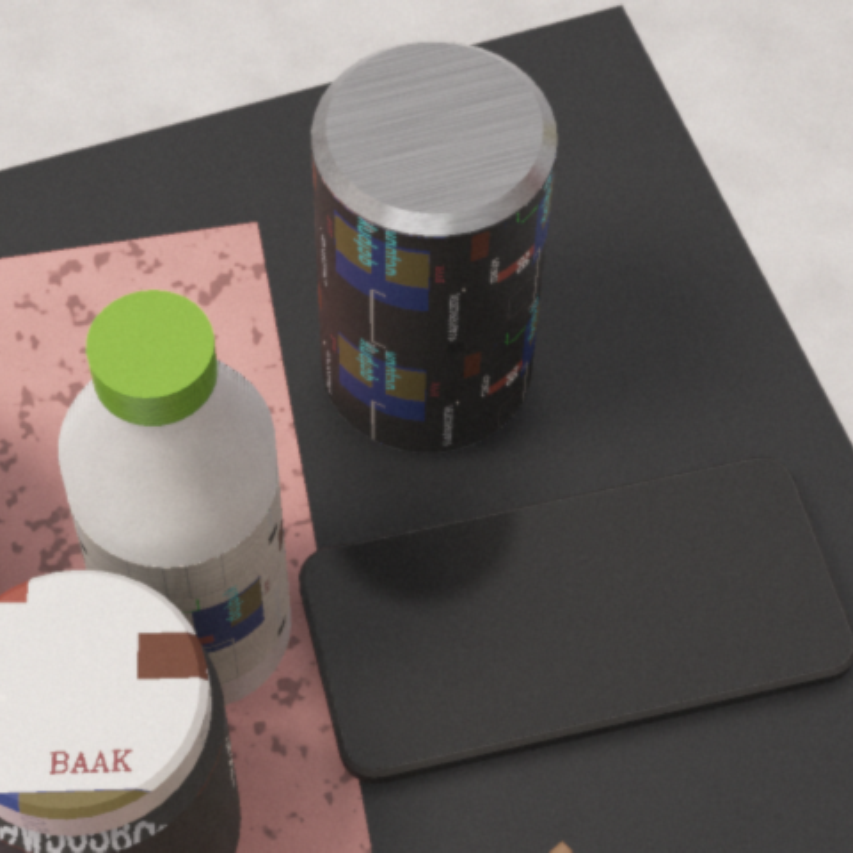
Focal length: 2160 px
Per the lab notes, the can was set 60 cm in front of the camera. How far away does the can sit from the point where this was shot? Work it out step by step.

Depth ≈ 60.0 cm (as stated)
There's nothing to calculate: the depth is 60.0 cm.
